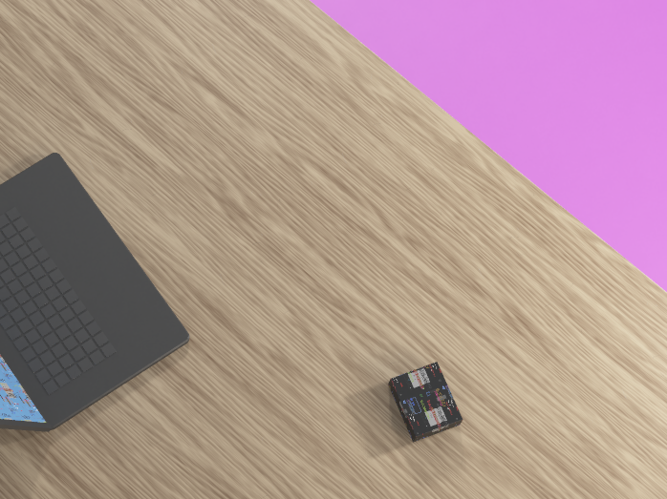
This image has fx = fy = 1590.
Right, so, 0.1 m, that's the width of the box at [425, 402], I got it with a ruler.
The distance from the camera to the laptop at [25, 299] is 3.06 m.
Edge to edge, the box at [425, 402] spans 0.1 m.
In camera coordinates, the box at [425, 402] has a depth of 2.97 m.
